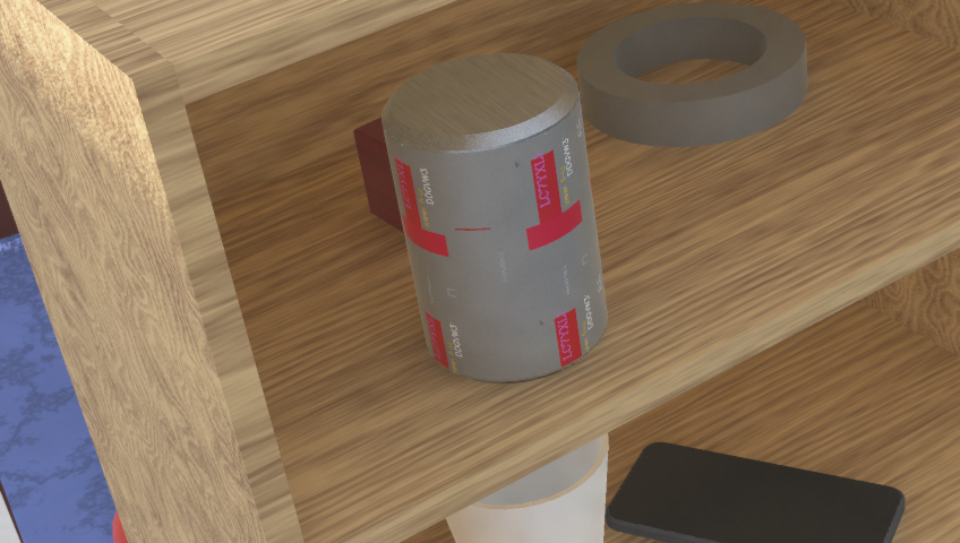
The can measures 7 cm across.
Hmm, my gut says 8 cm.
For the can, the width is 7 cm.
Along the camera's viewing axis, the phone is 82 cm out.
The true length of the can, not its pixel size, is 13 cm.
